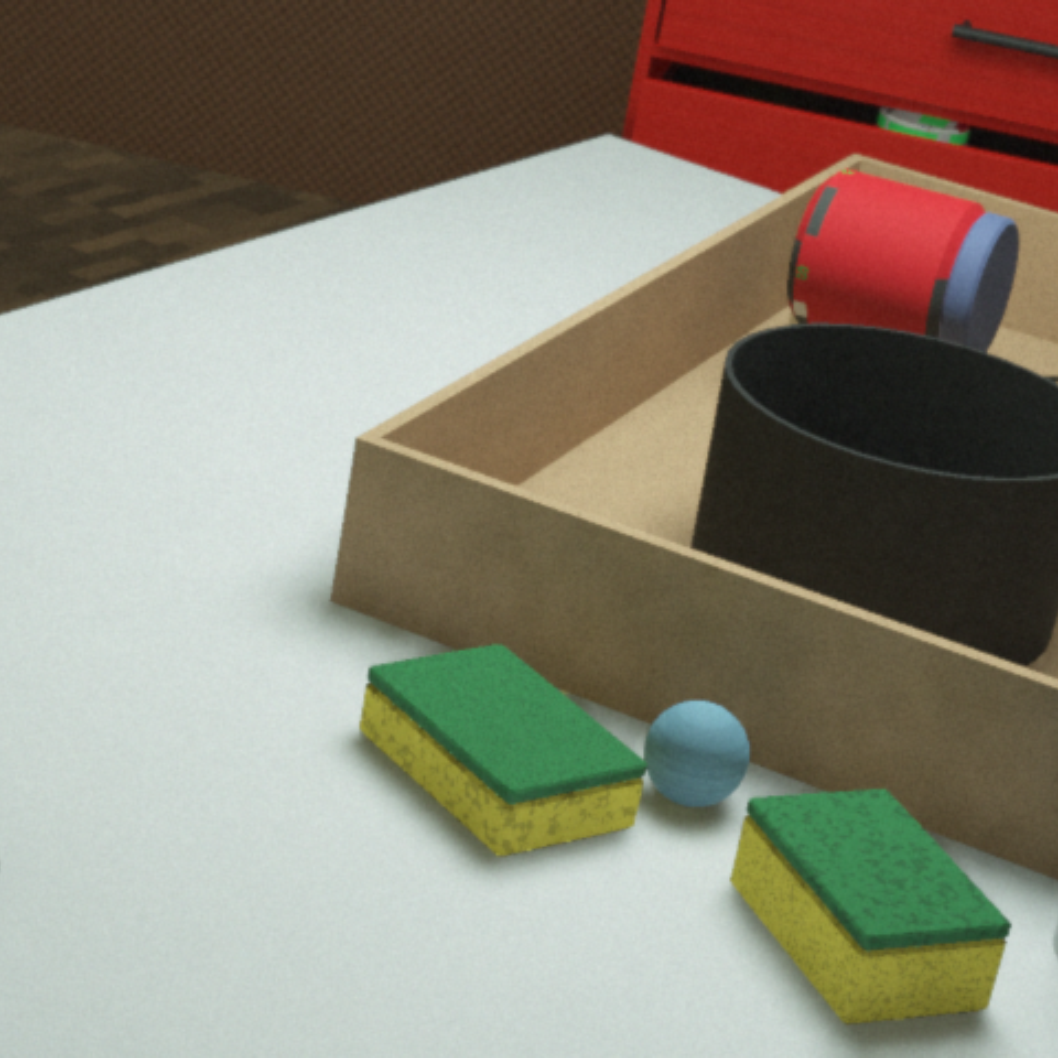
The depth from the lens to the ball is 40.5 inches.
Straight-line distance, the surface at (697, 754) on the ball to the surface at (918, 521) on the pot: 6.8 inches.
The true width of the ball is 1.5 inches.
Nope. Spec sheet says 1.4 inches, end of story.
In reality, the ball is 1.4 inches wide.
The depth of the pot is 41.6 inches.
